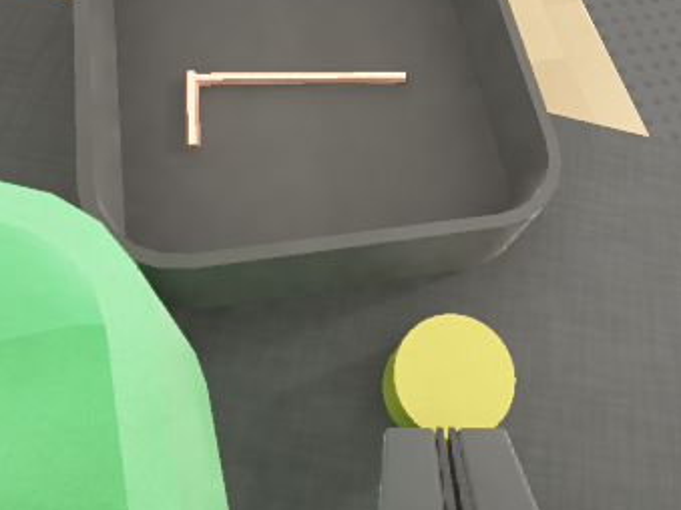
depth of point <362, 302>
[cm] ~18.6 centimeters
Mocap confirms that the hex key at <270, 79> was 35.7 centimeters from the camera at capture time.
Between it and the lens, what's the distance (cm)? 35.7 centimeters
